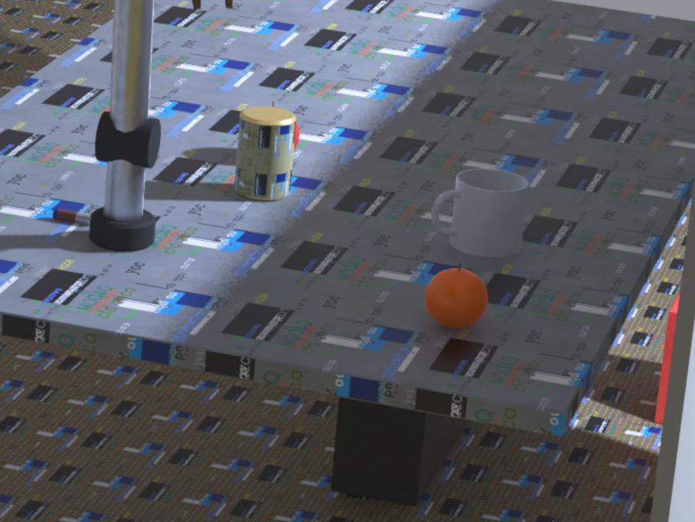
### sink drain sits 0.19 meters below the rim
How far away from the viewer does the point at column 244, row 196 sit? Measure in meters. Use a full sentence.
Measured from the camera, the point at column 244, row 196 is 4.02 meters away.

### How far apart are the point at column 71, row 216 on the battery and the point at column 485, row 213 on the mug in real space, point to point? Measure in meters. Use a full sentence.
As the crow flies, the point at column 71, row 216 on the battery to the point at column 485, row 213 on the mug is 0.52 meters.

